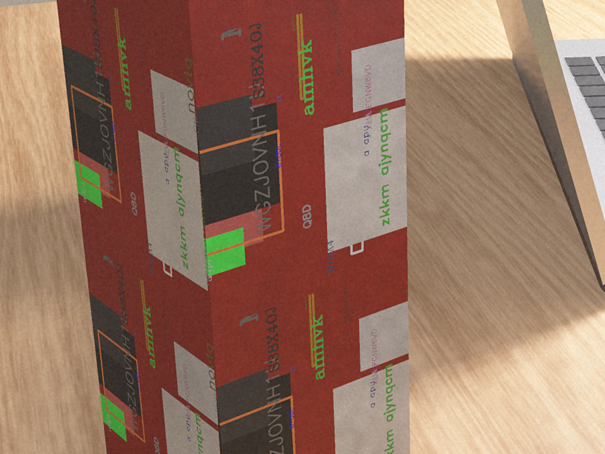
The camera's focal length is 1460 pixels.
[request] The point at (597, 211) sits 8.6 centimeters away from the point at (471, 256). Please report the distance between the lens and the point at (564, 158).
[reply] Approximately 65.8 centimeters.
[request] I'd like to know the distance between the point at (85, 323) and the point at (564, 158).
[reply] Approximately 23 centimeters.
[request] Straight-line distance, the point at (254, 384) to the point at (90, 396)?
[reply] Approximately 19.2 centimeters.
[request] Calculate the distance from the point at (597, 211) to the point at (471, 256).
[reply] 8.6 centimeters.
